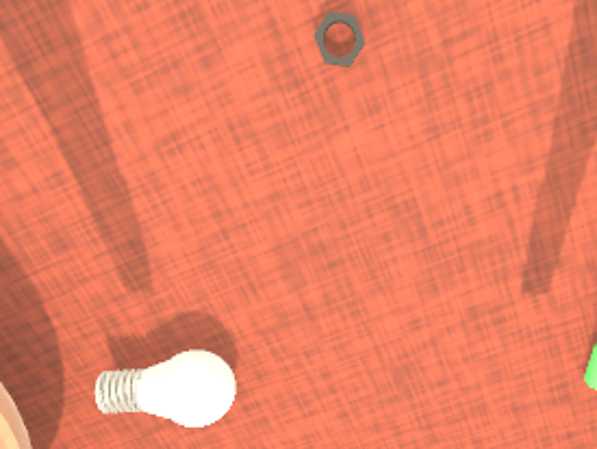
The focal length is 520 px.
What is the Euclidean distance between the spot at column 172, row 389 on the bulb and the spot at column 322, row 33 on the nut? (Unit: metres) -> 0.09 m
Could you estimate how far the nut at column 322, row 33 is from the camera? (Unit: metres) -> 0.123 m
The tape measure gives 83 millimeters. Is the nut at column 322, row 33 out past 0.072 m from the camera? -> yes
